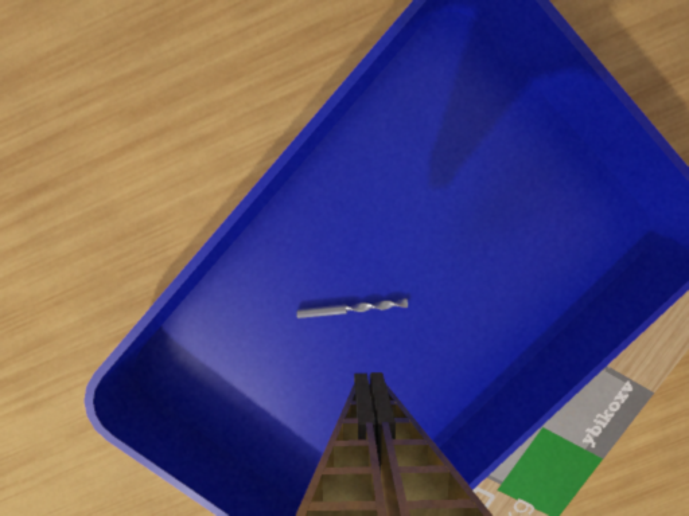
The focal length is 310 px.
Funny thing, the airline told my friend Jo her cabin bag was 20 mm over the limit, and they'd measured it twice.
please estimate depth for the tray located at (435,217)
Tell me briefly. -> Approximately 180 mm.
